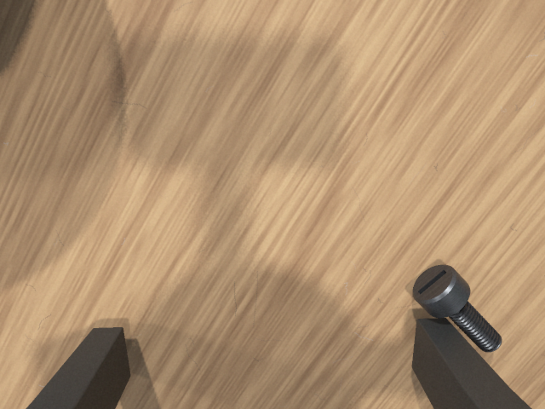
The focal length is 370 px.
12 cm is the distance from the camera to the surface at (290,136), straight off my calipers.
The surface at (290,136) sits 12 cm from the camera.
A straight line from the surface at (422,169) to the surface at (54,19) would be 12.2 cm long.
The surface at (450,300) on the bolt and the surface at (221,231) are 7.7 cm apart.
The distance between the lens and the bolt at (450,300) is 11.8 cm.
